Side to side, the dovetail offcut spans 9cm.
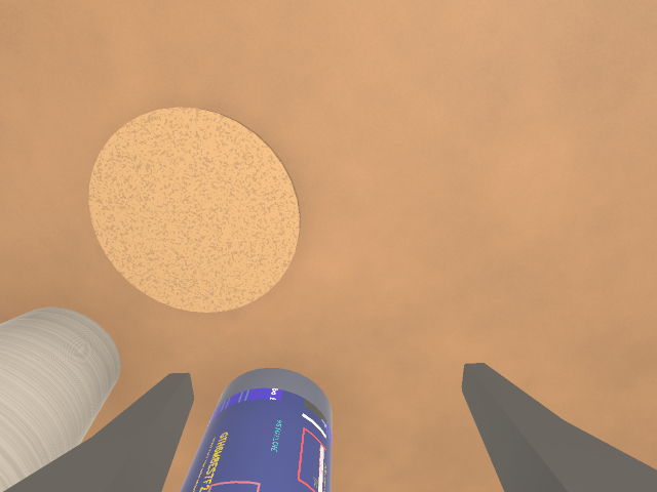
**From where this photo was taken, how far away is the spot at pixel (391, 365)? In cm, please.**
About 18.3cm.

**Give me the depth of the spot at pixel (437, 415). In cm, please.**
About 19.2cm.

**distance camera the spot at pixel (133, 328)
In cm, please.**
I'd say 17.9cm.

